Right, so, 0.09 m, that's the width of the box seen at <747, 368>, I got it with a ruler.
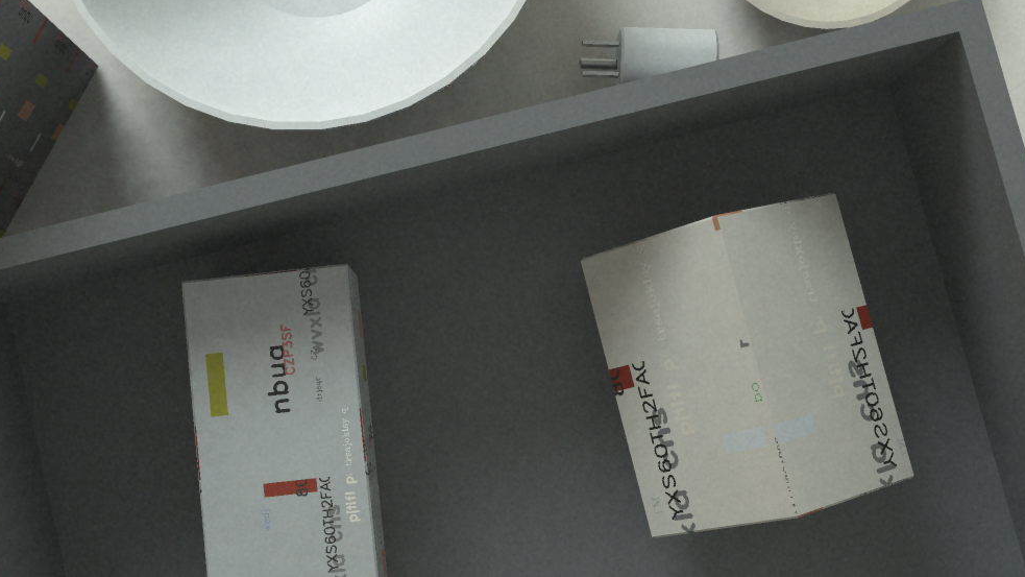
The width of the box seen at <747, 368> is 0.09 m.
